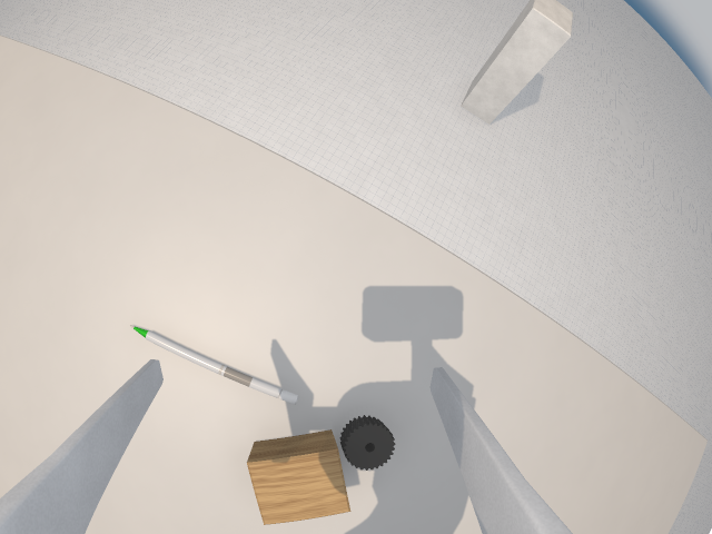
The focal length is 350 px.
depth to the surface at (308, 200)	25.8 centimeters
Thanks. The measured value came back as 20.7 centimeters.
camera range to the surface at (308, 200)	20.7 centimeters
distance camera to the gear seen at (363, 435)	17.2 centimeters
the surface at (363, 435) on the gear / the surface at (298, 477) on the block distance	4.3 centimeters
